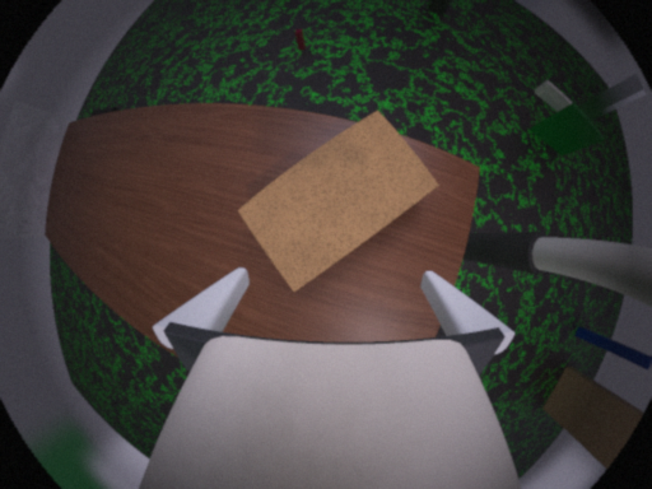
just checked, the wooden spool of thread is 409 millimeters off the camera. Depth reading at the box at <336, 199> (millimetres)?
280
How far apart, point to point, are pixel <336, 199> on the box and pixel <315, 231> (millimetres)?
49
